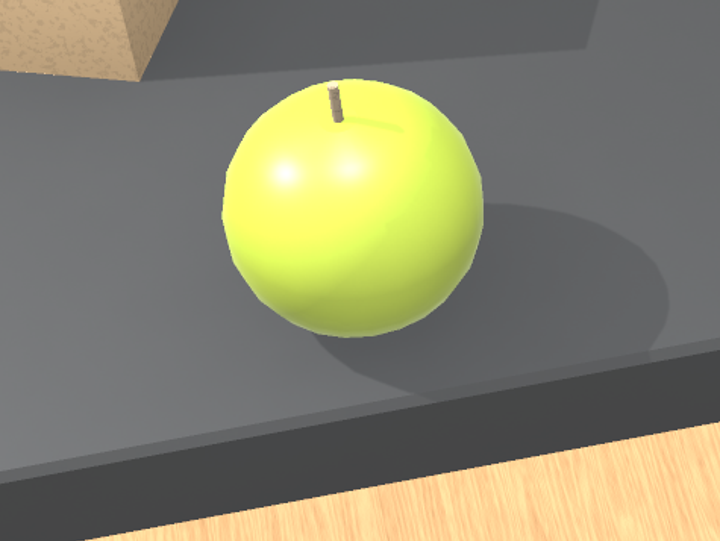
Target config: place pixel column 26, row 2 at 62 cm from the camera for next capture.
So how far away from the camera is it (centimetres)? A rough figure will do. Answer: approx. 56 cm
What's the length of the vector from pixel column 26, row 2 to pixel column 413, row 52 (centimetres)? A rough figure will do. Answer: approx. 10 cm
